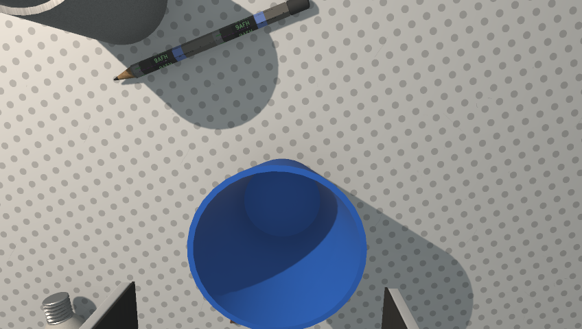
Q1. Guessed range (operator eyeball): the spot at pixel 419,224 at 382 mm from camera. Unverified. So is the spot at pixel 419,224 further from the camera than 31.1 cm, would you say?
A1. nope

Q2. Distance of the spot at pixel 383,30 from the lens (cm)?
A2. 23.3

